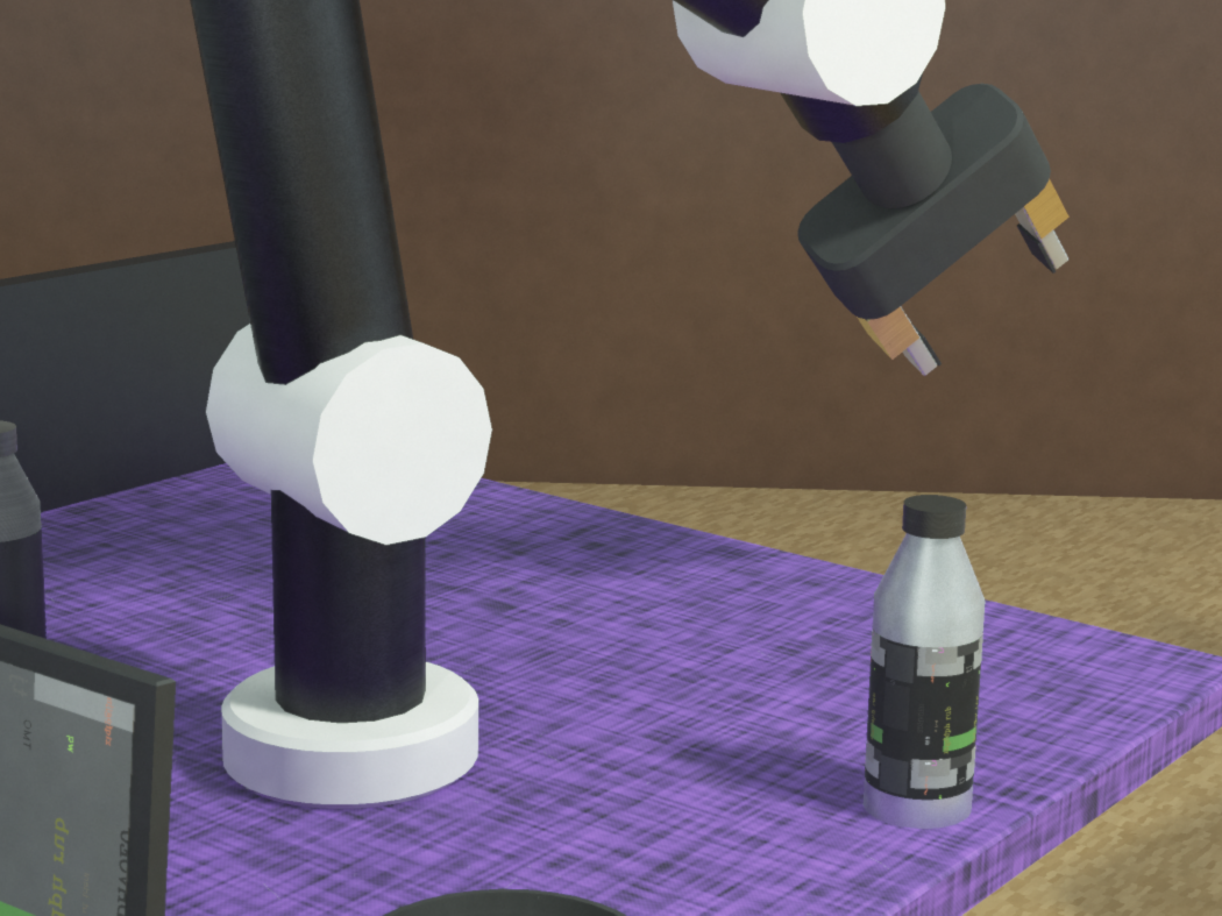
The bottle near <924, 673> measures 0.052 m across.
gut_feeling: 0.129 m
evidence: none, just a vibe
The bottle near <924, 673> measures 0.052 m across.
